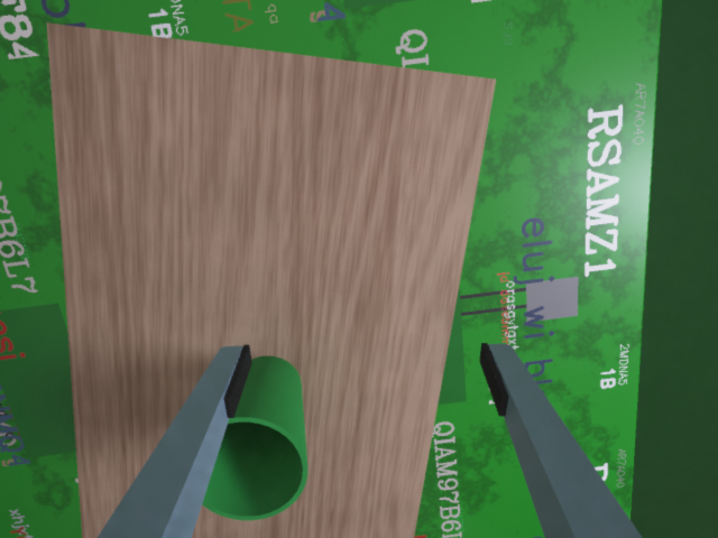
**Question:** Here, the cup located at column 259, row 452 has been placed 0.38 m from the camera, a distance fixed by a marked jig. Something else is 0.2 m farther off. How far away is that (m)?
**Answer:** That would be 0.58 m.

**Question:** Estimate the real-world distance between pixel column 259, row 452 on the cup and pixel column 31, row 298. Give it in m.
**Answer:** I get 0.226 m.

